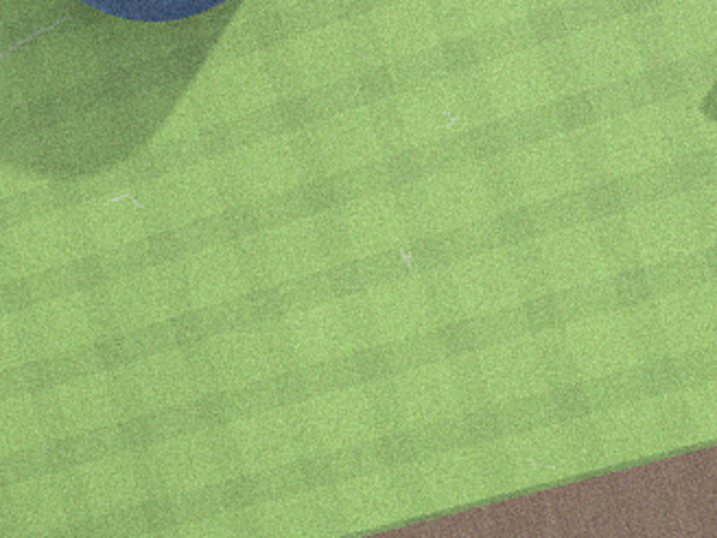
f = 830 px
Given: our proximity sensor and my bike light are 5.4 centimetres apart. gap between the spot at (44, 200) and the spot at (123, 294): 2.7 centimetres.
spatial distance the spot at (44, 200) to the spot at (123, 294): 2.7 centimetres
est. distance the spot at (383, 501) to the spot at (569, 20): 10.2 centimetres
